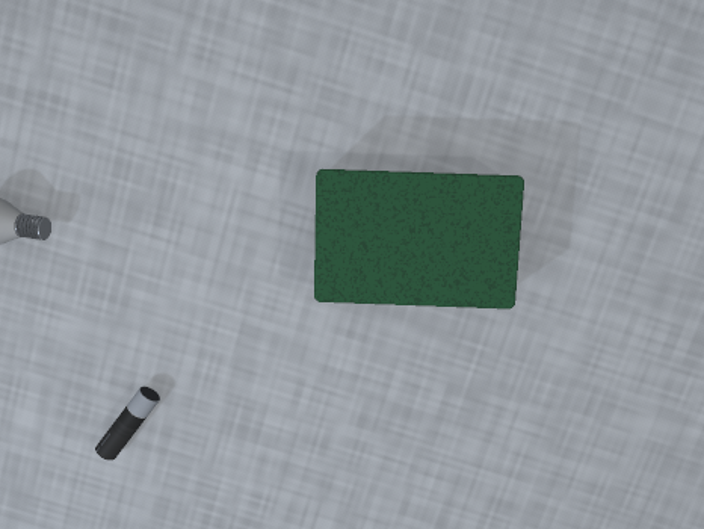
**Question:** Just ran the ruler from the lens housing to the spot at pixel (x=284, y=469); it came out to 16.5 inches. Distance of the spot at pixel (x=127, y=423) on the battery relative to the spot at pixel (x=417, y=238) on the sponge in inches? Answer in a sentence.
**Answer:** I get 9.4 inches.

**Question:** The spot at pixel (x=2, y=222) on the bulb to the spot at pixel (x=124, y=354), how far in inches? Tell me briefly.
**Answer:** 4.5 inches

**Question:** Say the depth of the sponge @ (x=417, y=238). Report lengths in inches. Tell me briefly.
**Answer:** 13.9 inches.

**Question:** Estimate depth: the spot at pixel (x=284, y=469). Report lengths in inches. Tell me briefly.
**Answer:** Using the given value, 16.5 inches.

